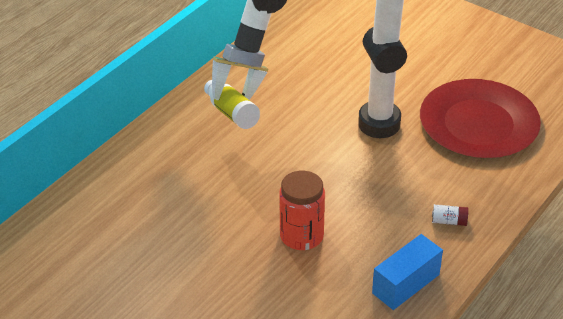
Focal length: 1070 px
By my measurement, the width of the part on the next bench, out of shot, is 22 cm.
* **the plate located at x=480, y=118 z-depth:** 211 cm.
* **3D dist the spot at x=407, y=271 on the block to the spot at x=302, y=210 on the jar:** 20 cm.
